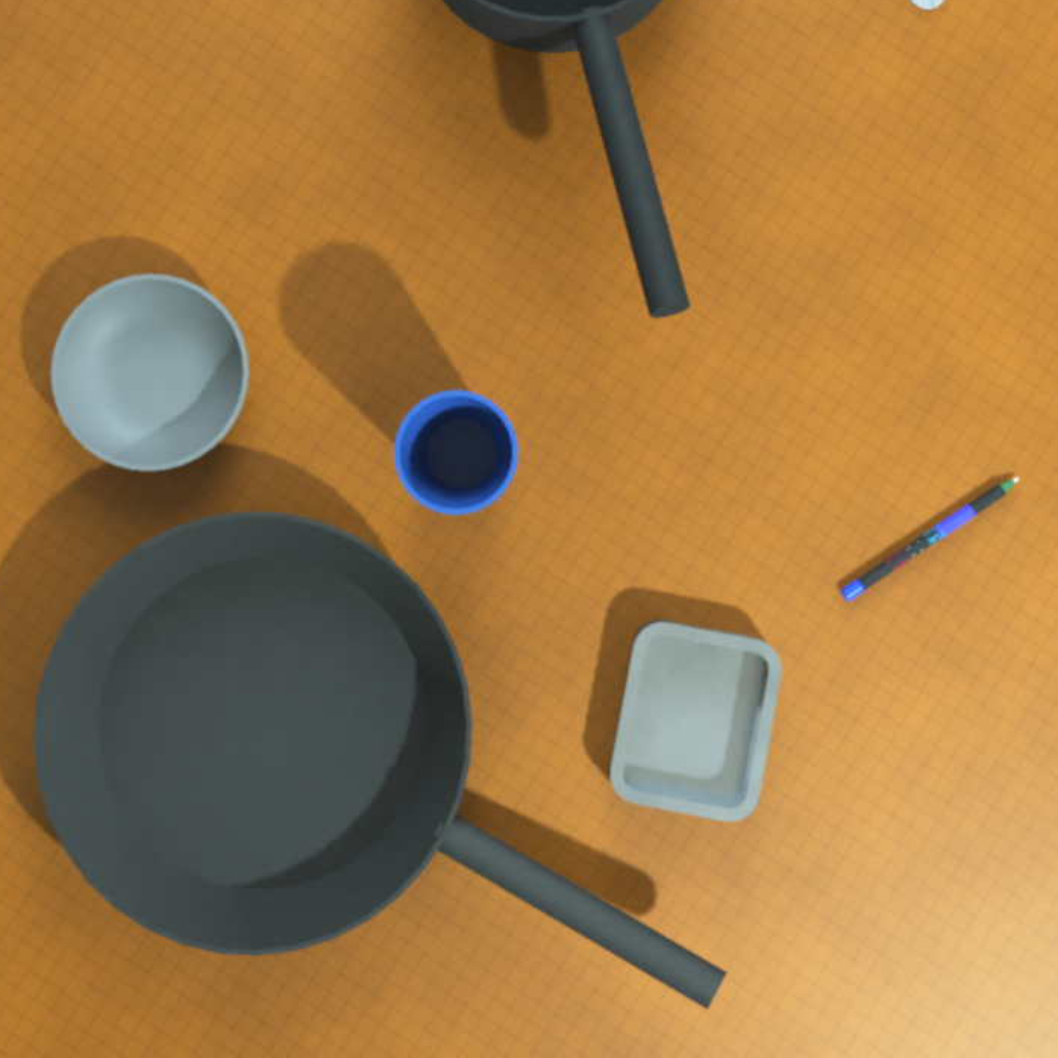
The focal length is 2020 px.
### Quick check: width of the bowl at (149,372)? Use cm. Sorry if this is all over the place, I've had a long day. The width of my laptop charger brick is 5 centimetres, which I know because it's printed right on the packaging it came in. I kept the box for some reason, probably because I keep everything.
11 centimeters or so.

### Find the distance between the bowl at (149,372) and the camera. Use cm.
116.3 centimeters from the camera.

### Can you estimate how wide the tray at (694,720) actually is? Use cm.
Roughly 8.5 centimeters.

